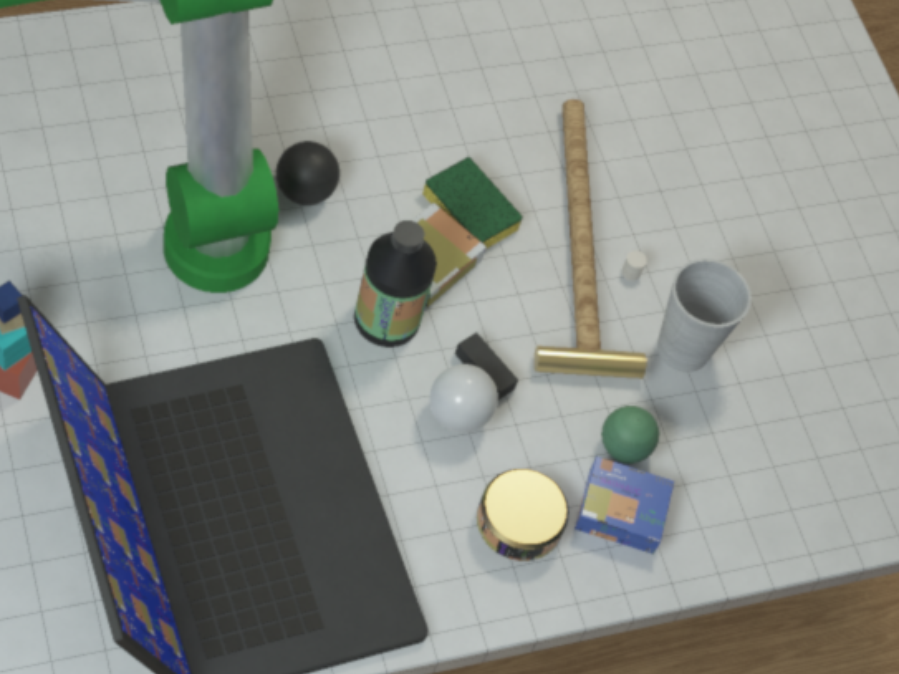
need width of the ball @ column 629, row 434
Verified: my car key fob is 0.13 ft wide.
0.2 ft.
